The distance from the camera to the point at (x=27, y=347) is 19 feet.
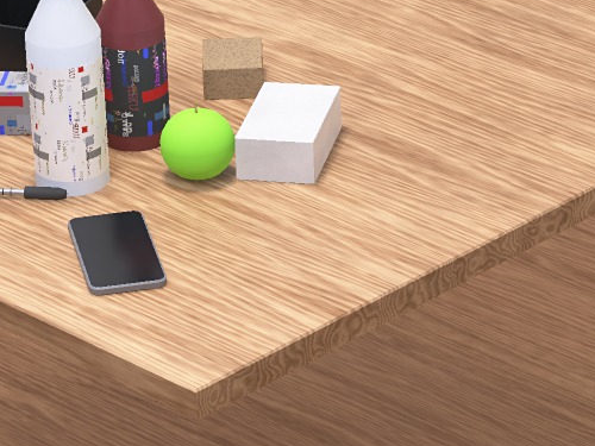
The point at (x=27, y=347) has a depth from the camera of 19 feet.
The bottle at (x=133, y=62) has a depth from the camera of 13.1 feet.
